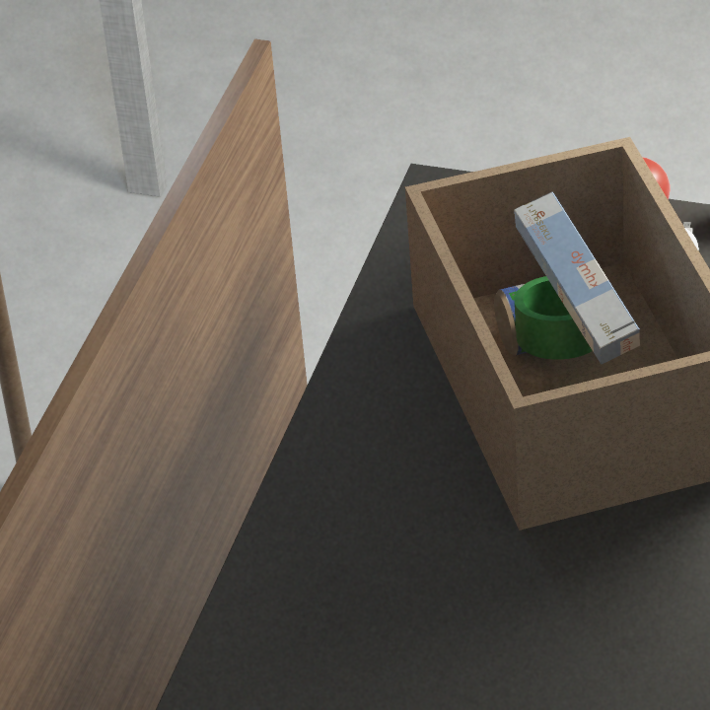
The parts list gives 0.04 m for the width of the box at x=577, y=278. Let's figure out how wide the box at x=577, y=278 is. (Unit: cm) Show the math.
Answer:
Actual span = 4.0 cm (your figure)
There's nothing to calculate: the width is 4.0 cm.
